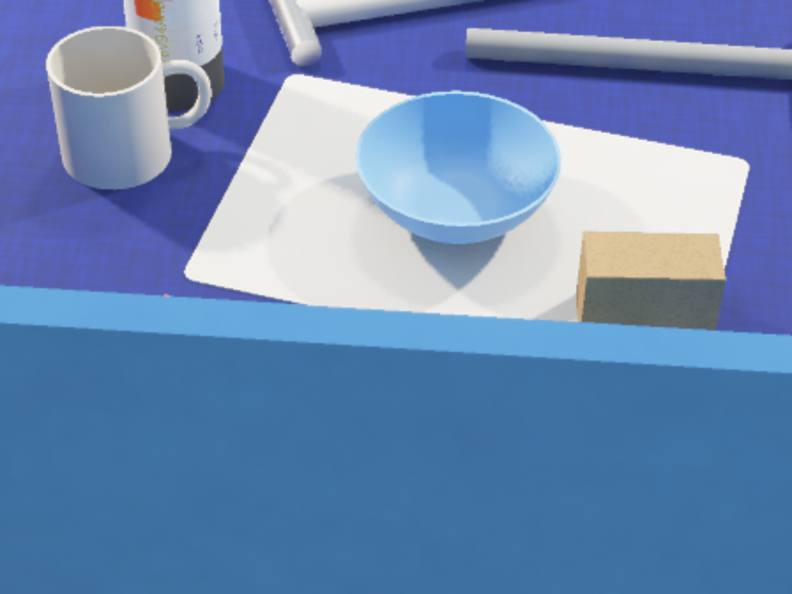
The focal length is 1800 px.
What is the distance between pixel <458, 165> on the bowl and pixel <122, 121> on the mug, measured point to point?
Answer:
Just about 0.27 m.
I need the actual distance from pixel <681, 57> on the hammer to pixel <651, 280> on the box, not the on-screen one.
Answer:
~0.32 m
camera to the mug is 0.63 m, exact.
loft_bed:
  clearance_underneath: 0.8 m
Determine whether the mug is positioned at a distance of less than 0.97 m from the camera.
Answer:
Yes
